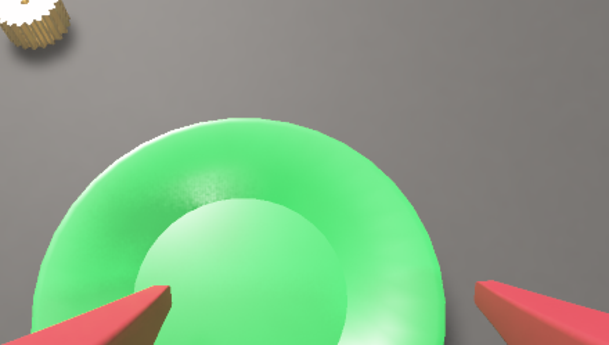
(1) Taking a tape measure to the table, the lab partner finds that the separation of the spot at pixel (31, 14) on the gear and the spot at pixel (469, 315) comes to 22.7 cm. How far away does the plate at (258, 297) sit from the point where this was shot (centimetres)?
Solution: 15.4
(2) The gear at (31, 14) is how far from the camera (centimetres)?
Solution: 20.5
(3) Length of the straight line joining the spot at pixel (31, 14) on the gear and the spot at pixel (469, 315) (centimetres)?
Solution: 22.7
